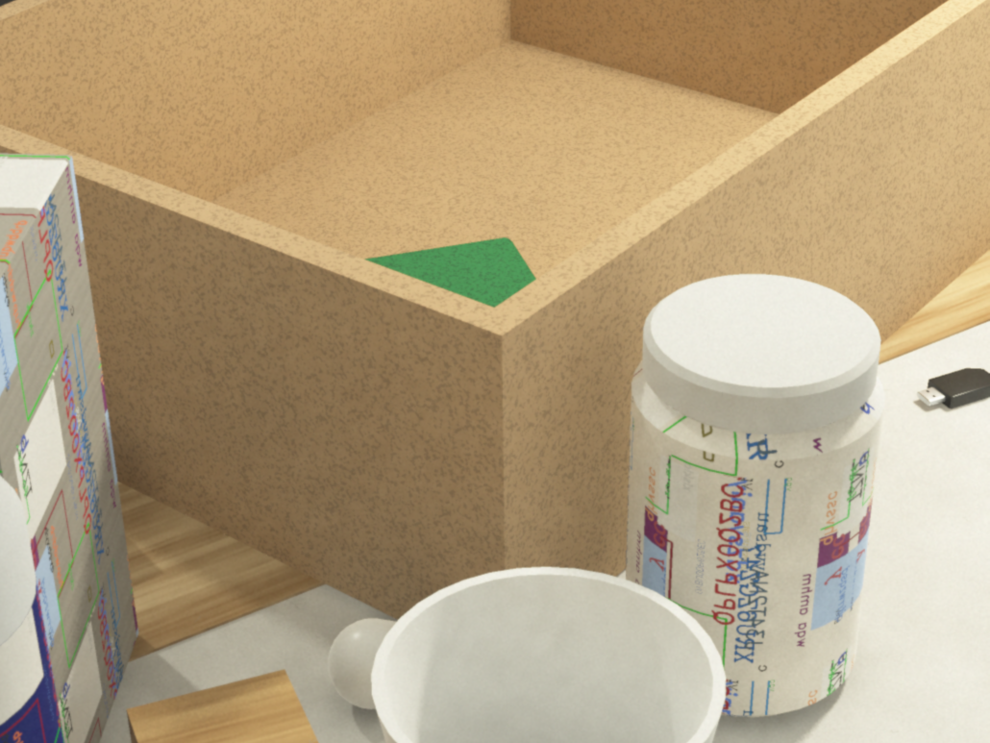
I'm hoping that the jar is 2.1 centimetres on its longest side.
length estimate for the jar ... 12.8 centimetres
